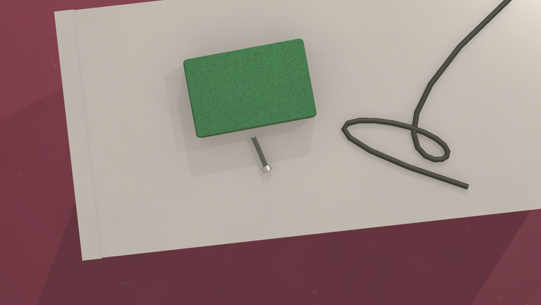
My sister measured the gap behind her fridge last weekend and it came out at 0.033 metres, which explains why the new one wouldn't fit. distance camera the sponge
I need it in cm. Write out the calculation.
Physical span ≈ 9.2 cm
Edges: (190, 99), (309, 77)
Span in pixels = √((309 - 190)² + (99 - 77)²) = 121 px
Focal length ≈ 1020 px
Distance from the camera = focal length · physical span / span in pixels = 1020 · 9.2 / 121 = 77.6 cm
